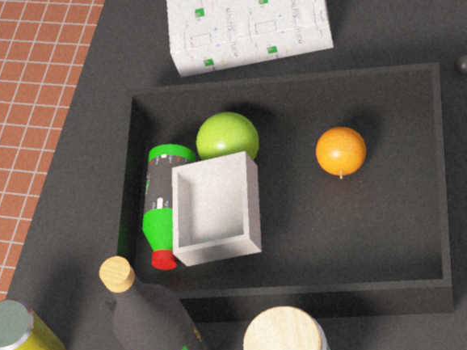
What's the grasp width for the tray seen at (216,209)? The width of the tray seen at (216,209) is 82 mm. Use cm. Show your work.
Physical size ≈ 8.2 cm, as given
So the width is 8.2 cm.
